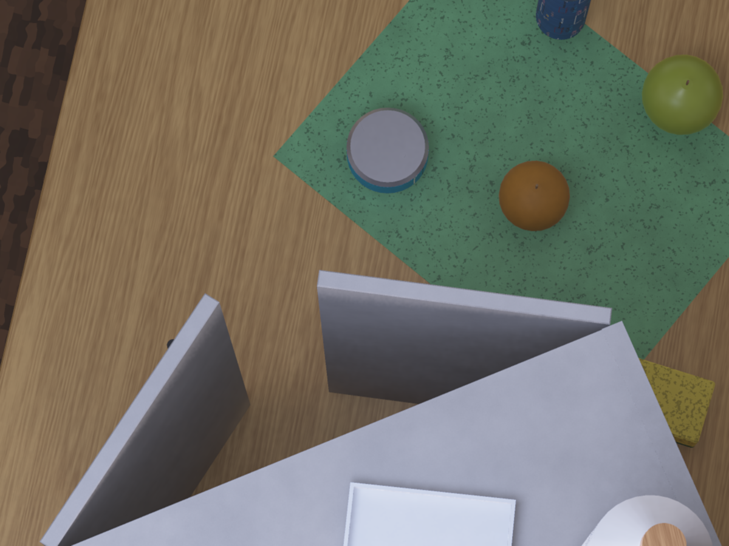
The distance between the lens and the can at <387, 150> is 2.6 m.
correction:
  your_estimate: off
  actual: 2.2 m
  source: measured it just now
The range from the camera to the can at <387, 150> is 2.2 m.
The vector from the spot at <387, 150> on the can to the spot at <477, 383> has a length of 0.5 m.
